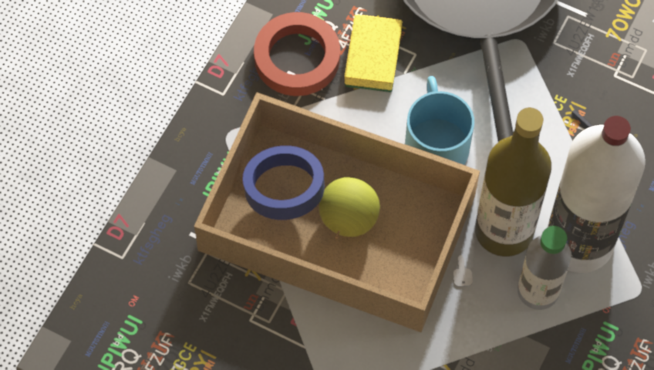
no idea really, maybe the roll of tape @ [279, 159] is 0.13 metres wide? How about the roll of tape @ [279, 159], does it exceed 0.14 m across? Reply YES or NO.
NO

